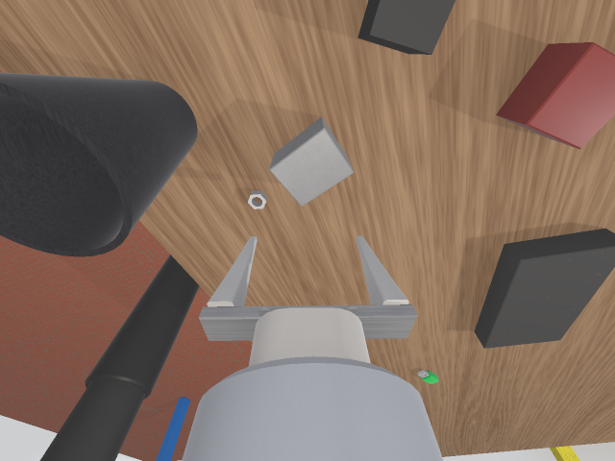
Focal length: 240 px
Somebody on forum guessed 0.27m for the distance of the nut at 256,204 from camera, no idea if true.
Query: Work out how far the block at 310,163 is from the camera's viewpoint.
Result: 0.146m.
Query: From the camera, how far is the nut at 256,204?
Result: 0.193m.
